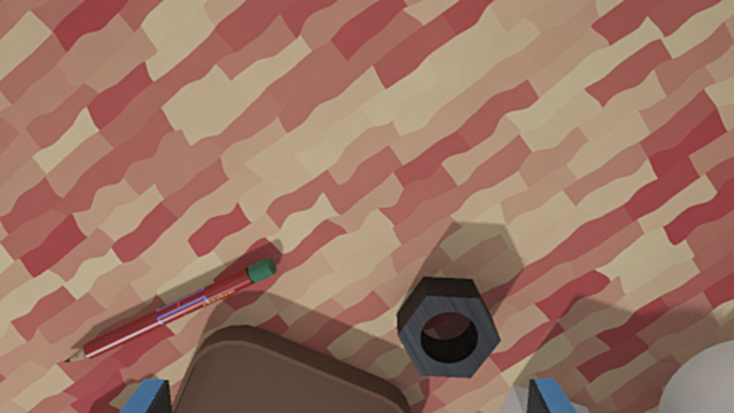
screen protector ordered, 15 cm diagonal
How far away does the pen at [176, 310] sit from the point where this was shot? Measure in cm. Approximately 25.8 cm
